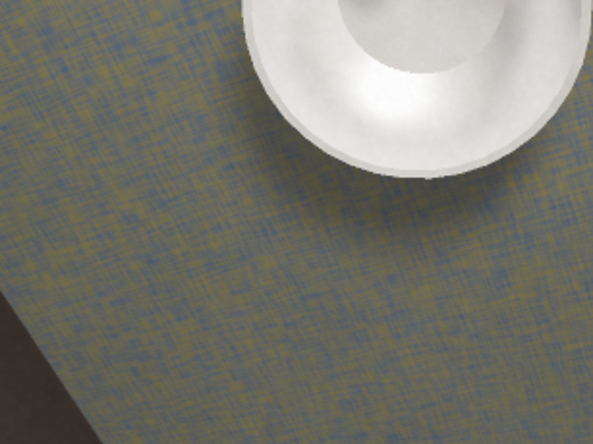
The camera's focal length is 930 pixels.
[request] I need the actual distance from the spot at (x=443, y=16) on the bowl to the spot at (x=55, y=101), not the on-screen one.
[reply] 156 mm.
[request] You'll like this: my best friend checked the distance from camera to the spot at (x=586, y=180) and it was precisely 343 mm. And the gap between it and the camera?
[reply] 343 mm.
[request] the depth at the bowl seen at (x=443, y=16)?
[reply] 319 mm.
